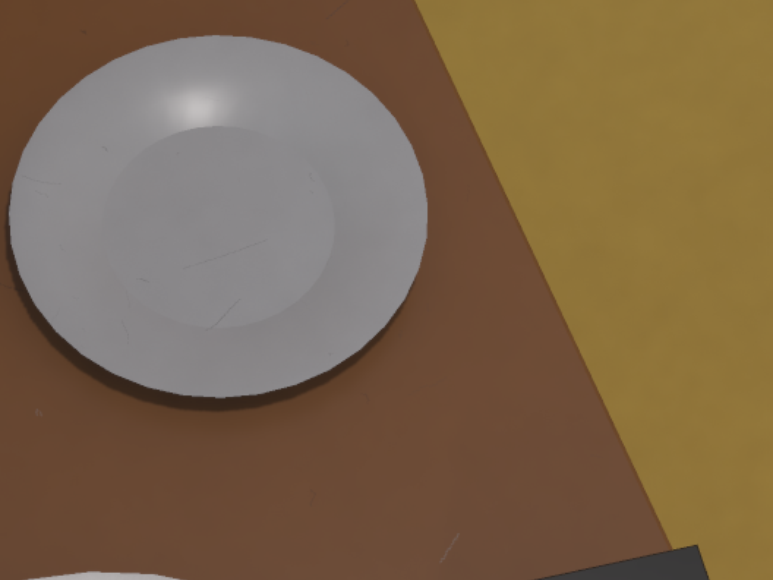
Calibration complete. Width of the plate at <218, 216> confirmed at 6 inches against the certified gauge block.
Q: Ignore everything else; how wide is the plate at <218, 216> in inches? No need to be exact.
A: 6 inches
